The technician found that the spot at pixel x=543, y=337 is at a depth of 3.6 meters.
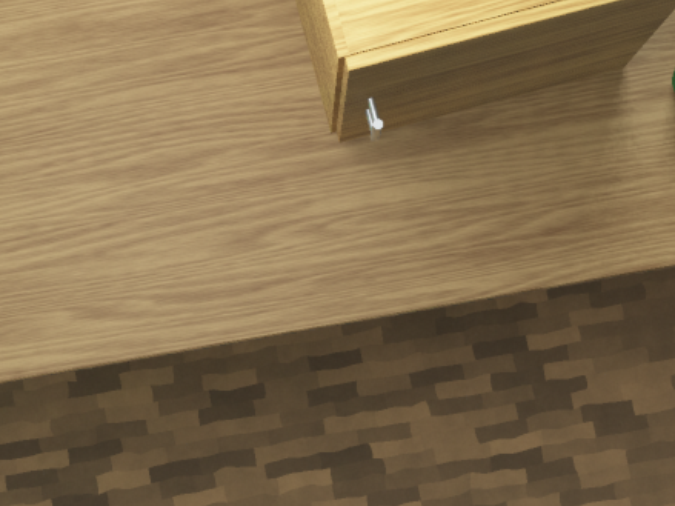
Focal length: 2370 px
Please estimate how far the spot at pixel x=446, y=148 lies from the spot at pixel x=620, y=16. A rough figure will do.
0.5 meters
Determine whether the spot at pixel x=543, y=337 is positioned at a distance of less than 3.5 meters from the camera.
no
